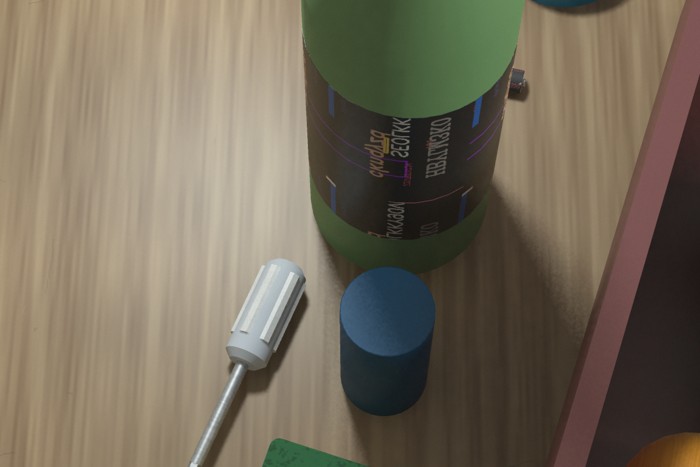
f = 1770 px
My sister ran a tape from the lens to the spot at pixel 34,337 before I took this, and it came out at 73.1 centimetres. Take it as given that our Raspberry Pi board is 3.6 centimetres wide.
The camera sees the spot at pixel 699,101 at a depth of 76.9 centimetres.
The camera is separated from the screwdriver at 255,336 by 71.1 centimetres.
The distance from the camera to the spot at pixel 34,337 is 73.1 centimetres.
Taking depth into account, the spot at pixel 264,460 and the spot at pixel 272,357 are 5.6 centimetres apart.
